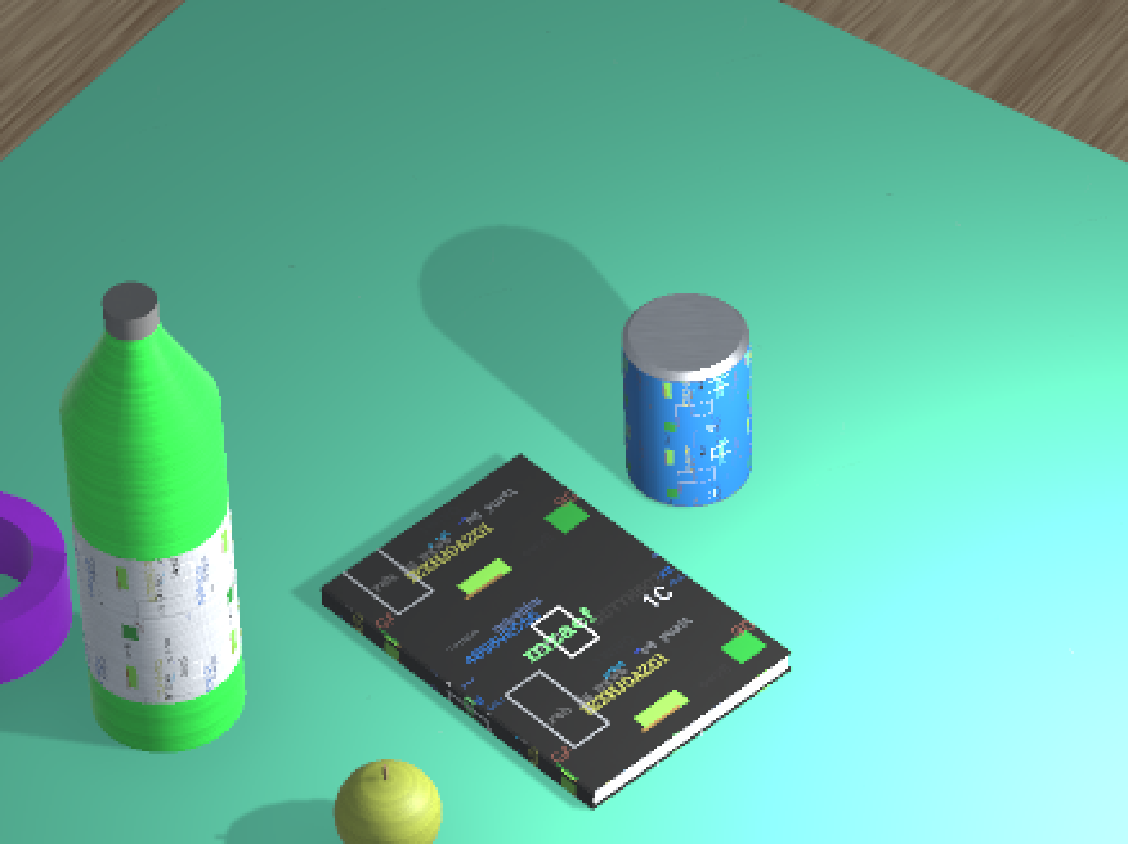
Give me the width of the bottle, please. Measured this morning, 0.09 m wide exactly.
0.09 m

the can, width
0.08 m

